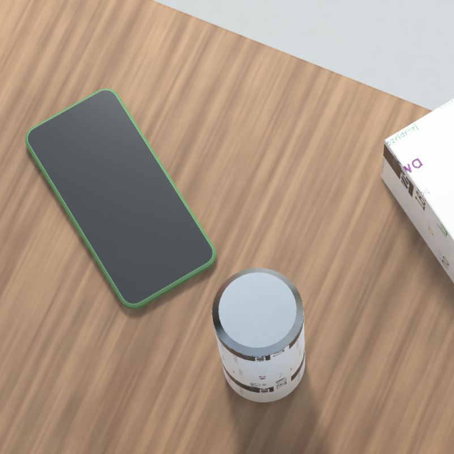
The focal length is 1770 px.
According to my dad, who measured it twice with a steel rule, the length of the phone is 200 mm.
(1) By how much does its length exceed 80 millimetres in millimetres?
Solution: 120
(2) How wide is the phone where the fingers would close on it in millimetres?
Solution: 96
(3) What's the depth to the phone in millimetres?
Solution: 1604
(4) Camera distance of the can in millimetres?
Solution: 1390
